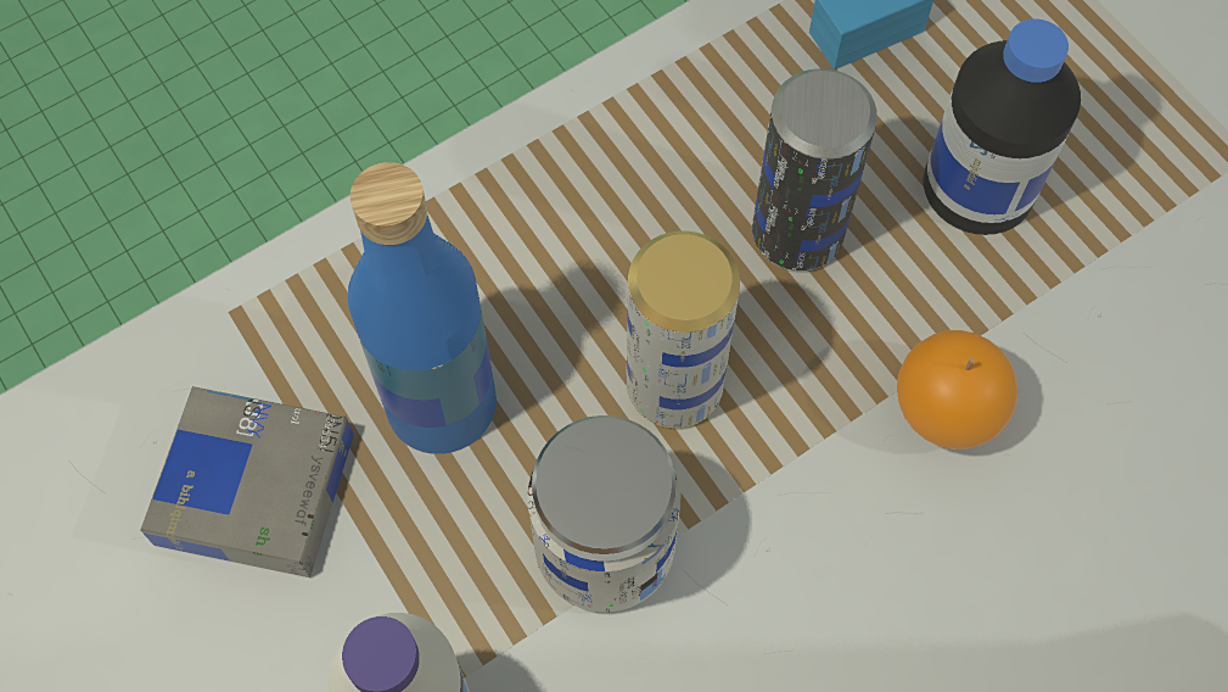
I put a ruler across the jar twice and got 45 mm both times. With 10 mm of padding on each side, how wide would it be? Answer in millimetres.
65 mm
